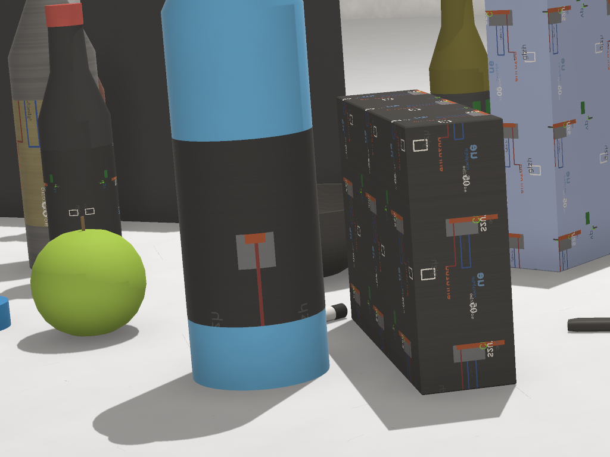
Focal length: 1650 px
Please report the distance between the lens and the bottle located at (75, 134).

1334 mm.

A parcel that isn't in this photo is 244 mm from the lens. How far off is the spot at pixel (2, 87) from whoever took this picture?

The depth is 1724 mm.

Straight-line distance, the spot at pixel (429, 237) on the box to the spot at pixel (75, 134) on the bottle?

They're about 461 mm apart.

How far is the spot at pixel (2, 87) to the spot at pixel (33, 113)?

About 324 mm apart.

